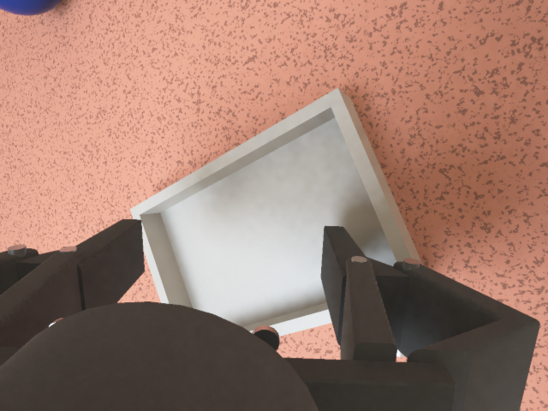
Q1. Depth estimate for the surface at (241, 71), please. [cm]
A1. 17.7

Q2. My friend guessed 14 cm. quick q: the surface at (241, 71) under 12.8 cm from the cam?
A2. no

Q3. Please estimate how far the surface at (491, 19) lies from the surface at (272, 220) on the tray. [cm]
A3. 11.7

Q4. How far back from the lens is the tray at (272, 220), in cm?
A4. 17

